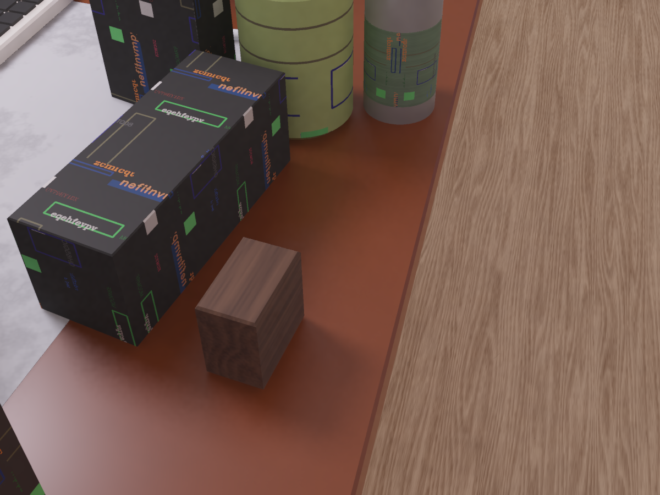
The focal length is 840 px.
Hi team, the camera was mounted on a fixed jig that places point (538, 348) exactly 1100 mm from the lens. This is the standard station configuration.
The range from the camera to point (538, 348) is 1100 mm.
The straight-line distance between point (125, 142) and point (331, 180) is 109 mm.
